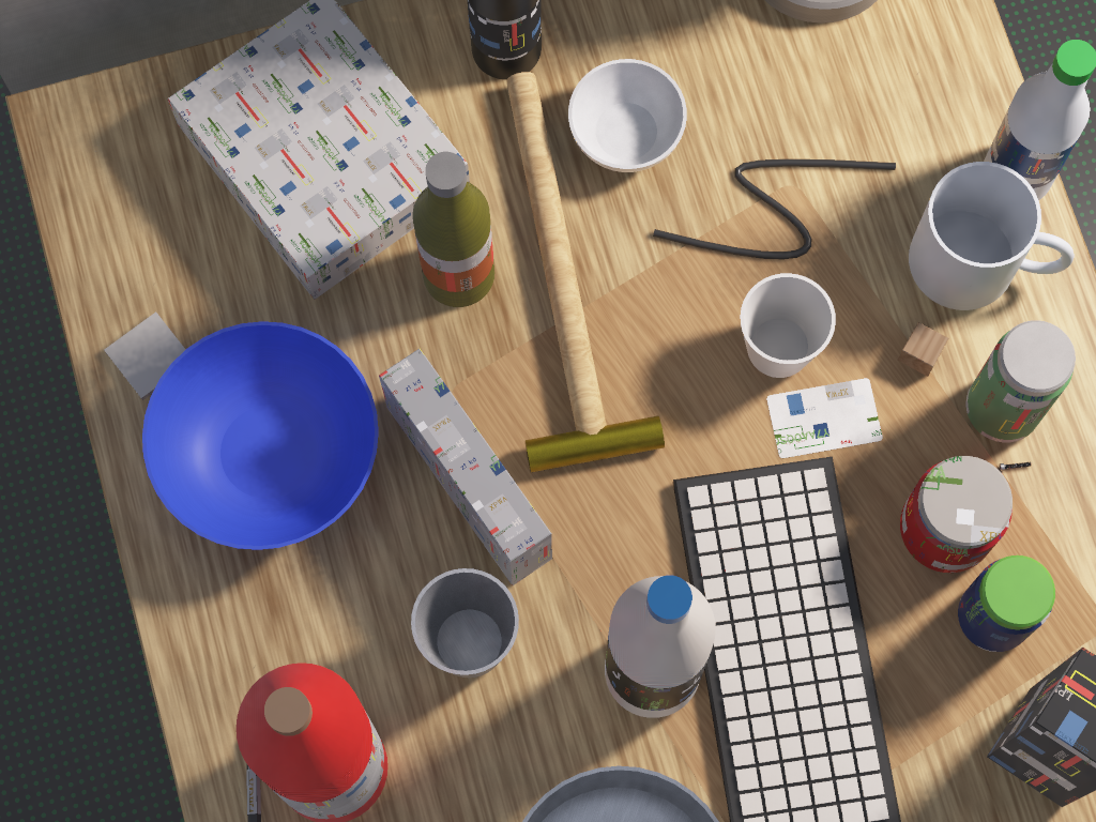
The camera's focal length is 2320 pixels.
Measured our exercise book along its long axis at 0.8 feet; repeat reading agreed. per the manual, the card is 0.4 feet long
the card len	0.4 feet
